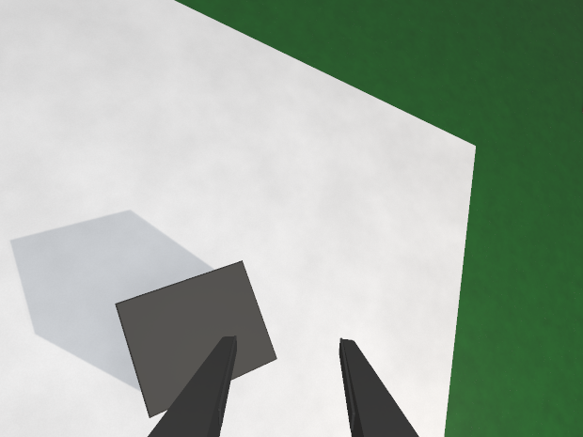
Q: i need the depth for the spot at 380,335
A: approx. 320 millimetres
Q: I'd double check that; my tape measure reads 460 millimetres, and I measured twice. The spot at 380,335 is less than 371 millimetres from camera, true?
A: no
